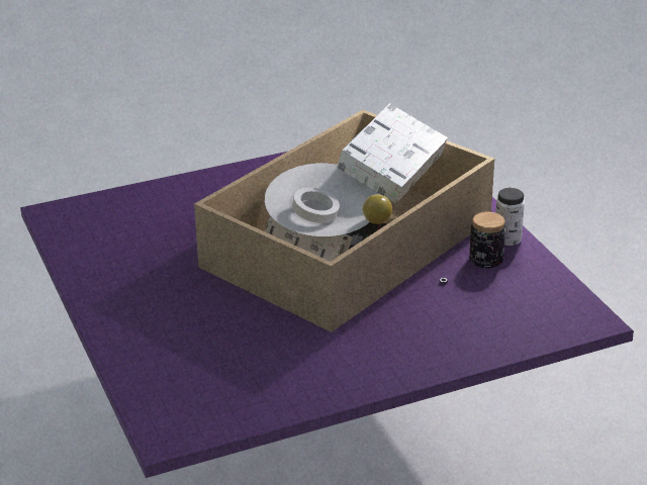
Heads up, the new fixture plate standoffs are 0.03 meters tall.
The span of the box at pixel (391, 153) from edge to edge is 0.17 meters.
